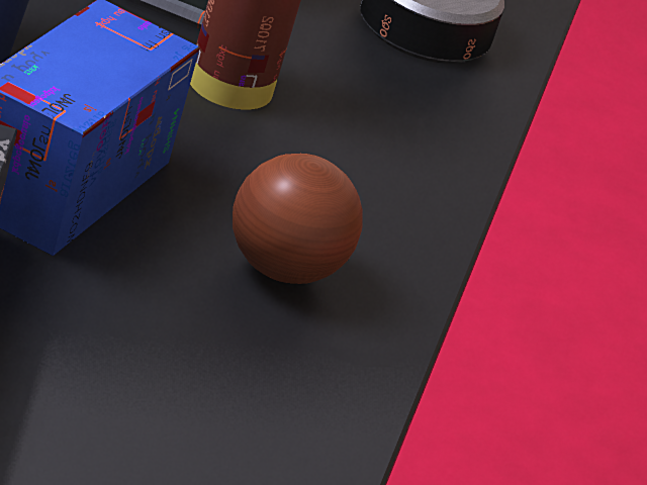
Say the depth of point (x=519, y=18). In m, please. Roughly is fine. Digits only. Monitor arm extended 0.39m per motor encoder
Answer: 1.6
